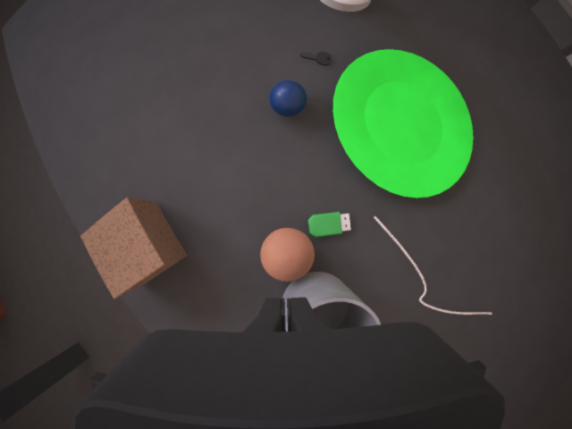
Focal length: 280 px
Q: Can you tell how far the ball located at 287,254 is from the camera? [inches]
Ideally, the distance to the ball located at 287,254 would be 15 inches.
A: About 11 inches
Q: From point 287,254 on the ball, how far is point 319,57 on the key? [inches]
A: About 10 inches
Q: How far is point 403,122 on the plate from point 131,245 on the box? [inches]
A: About 14 inches
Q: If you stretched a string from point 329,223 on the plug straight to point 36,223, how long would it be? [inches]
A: About 67 inches
